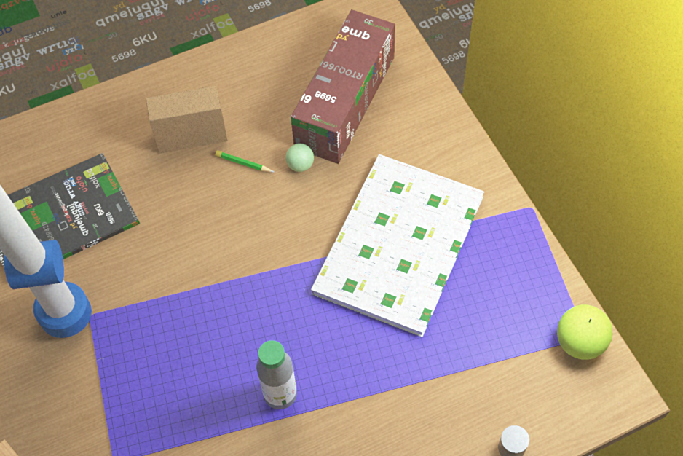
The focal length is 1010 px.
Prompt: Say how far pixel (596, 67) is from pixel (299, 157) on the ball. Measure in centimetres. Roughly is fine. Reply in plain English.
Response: About 46 centimetres.

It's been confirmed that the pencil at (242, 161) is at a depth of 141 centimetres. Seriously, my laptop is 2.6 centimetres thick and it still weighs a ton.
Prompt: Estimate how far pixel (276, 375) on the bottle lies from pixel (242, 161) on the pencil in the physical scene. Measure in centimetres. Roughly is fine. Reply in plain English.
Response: 37 centimetres

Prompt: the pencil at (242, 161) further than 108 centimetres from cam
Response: yep

